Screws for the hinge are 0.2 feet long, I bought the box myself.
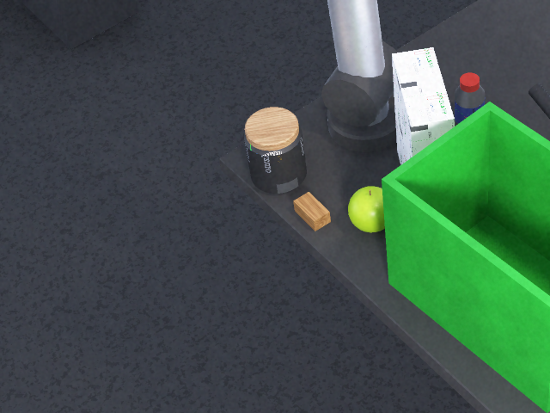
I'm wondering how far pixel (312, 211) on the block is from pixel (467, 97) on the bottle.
1 foot
